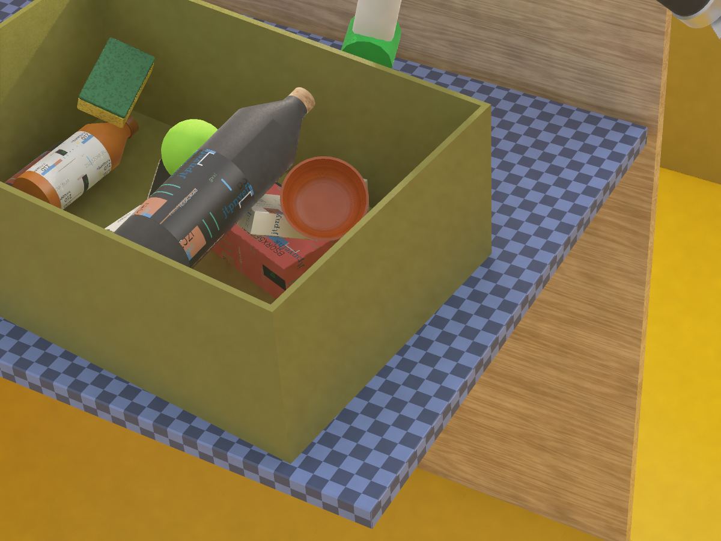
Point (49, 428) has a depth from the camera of 3 m.
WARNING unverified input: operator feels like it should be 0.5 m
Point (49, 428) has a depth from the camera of 3 m.
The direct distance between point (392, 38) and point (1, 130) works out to 0.5 m.
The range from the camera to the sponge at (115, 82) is 2.1 m.
